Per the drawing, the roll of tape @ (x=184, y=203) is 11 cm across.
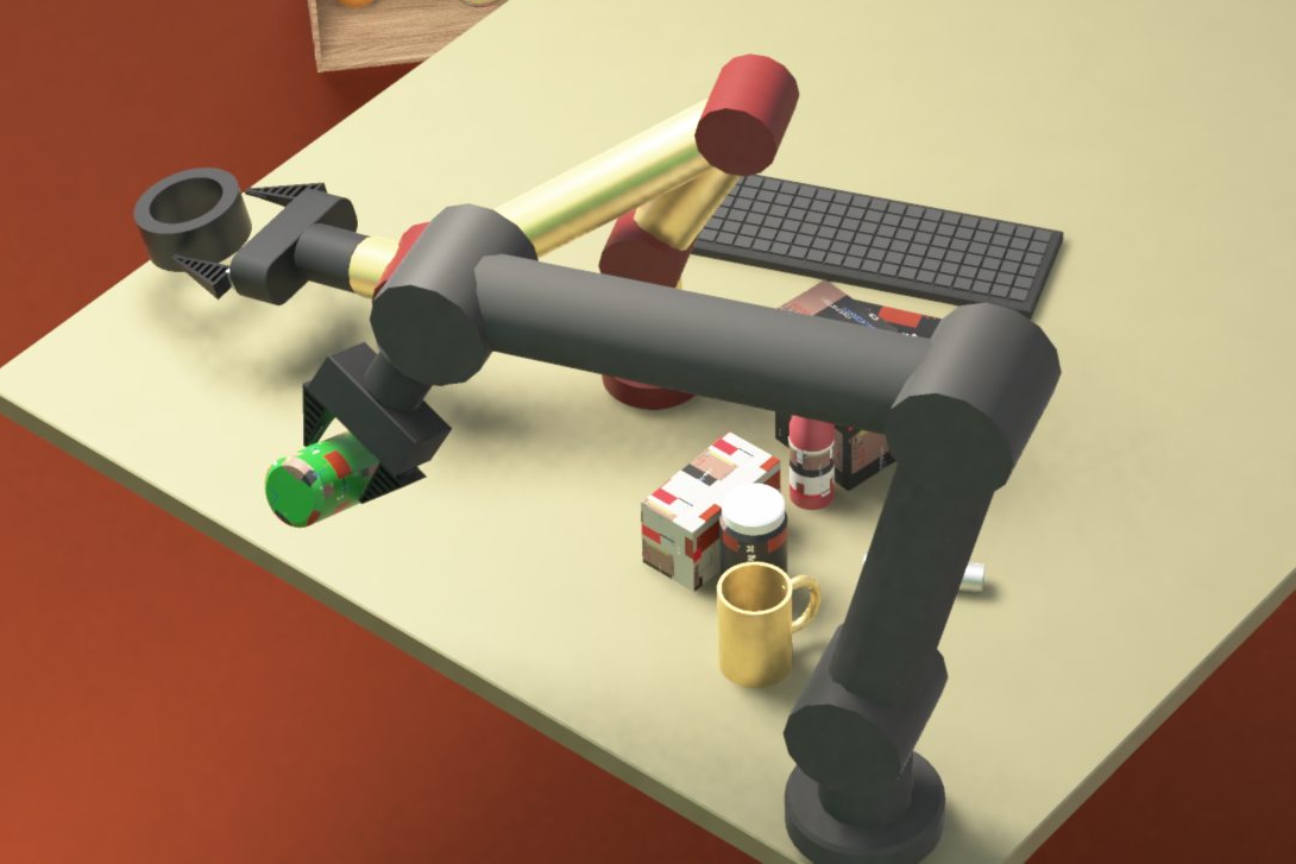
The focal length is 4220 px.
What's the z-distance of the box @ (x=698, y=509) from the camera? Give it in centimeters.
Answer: around 402 cm
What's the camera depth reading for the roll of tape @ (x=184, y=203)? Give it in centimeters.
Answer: around 438 cm
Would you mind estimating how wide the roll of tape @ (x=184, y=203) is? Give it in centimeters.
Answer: 11 cm
